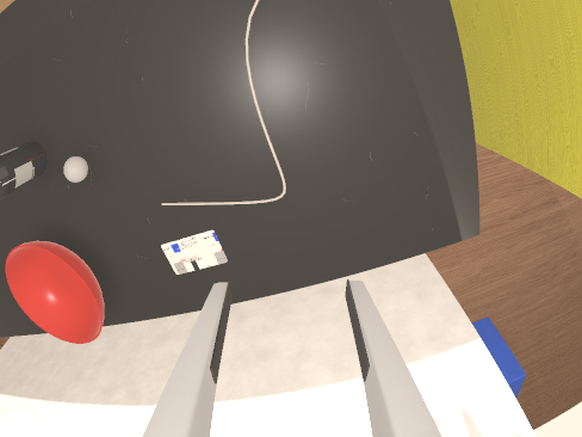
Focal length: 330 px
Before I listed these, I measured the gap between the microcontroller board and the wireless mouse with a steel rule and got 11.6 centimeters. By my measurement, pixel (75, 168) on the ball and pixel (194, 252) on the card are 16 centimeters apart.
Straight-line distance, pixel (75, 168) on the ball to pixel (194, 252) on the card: 16 centimeters.
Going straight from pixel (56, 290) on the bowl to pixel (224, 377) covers 31.1 centimeters.
